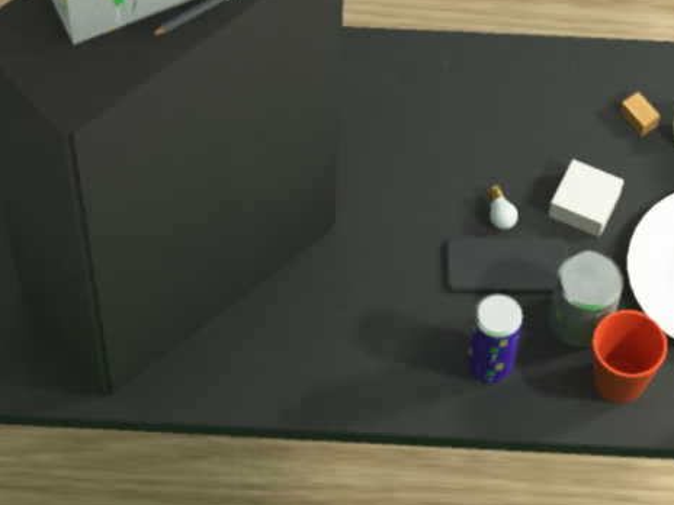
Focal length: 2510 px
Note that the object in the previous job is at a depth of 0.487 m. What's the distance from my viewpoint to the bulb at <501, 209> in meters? About 2.98 metres.
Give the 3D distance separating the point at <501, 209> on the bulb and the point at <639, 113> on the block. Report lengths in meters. Around 0.22 metres.
